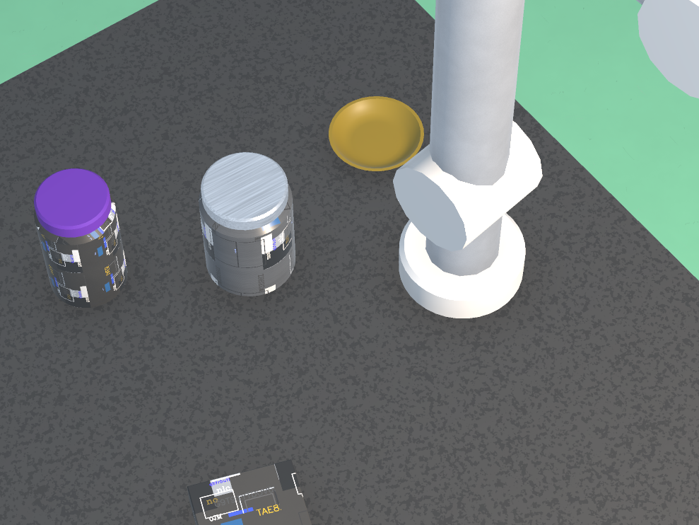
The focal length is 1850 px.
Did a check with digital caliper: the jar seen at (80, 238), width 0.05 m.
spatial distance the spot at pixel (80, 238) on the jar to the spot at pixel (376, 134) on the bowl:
0.24 m
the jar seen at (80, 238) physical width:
0.05 m
